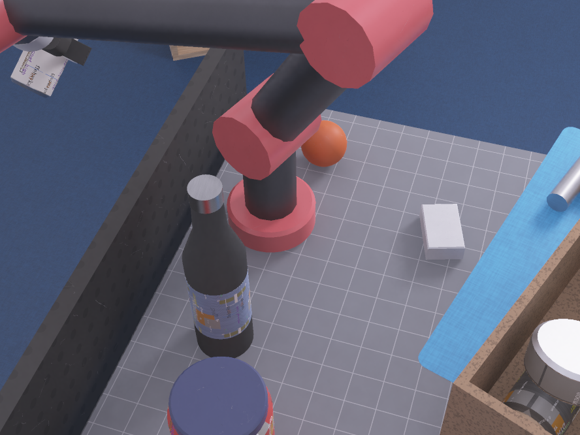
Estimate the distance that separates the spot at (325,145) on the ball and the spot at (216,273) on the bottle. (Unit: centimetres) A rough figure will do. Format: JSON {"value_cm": 30}
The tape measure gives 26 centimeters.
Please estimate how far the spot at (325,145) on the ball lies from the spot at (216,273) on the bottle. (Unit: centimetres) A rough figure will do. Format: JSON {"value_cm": 26}
